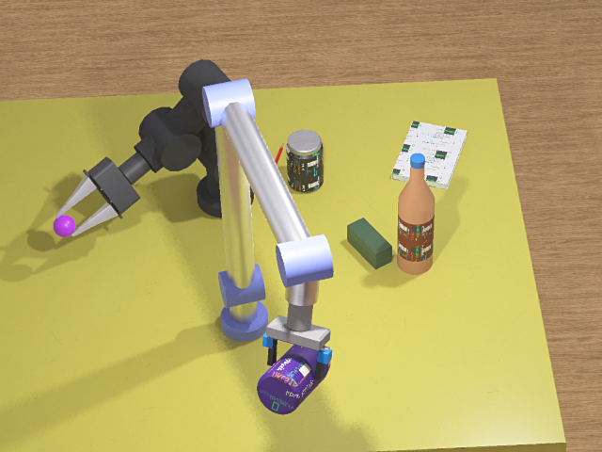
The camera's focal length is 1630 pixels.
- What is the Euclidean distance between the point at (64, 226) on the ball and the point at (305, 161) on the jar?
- 0.55 m.
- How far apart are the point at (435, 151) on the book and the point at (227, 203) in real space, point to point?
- 0.78 m.
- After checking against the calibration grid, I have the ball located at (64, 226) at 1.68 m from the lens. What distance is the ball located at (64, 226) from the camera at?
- 1.68 m.
